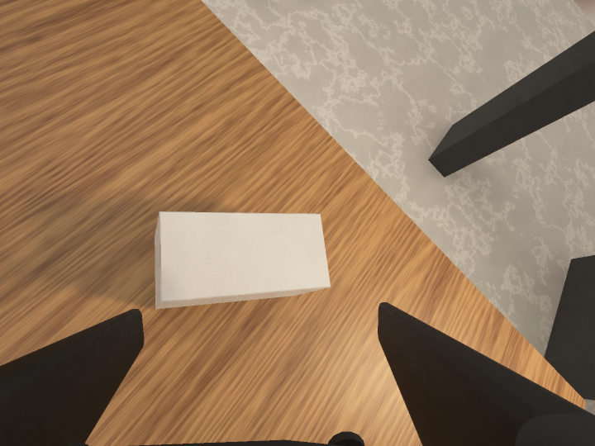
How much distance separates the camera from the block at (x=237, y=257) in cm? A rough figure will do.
Approximately 17cm.
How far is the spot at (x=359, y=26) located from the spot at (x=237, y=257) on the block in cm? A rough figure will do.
That's roughly 190cm.
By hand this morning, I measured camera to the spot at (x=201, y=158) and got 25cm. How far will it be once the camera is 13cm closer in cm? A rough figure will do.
Going by the figure you gave, it's 12cm.
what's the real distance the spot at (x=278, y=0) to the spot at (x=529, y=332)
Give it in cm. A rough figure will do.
204cm
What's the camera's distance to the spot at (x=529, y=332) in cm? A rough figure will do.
171cm from the camera.
